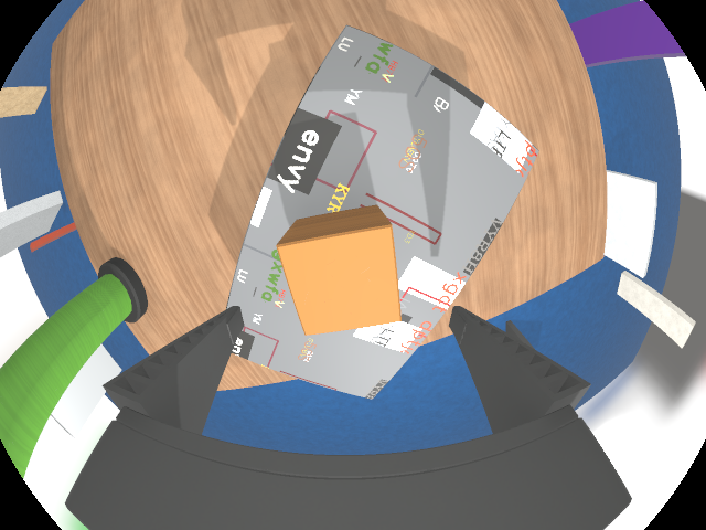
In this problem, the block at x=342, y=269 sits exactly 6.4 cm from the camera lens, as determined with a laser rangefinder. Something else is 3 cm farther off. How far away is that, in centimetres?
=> 9.4 cm
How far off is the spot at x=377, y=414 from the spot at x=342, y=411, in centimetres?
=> 22.6 cm
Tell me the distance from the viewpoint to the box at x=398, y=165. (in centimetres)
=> 8.1 cm
